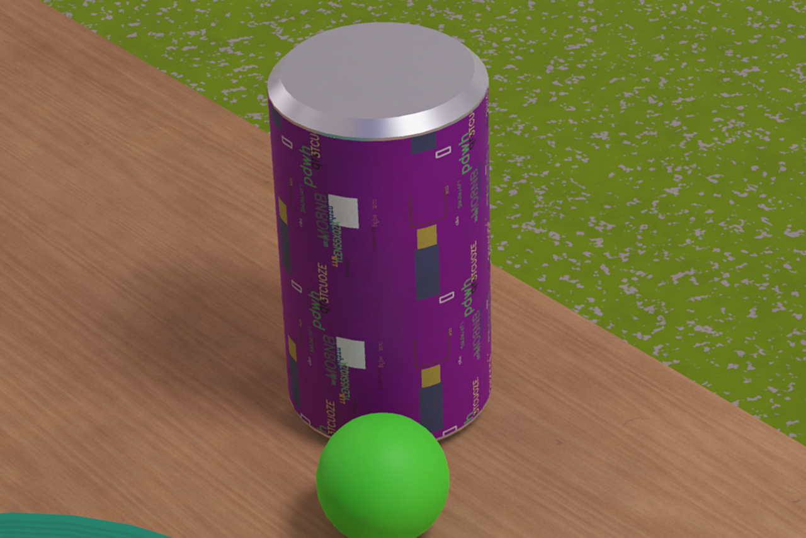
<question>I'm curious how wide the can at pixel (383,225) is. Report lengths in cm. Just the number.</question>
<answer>6</answer>
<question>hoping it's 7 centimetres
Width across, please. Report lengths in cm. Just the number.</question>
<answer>6</answer>
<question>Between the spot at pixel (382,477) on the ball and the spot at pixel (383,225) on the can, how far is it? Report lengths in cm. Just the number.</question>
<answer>7</answer>
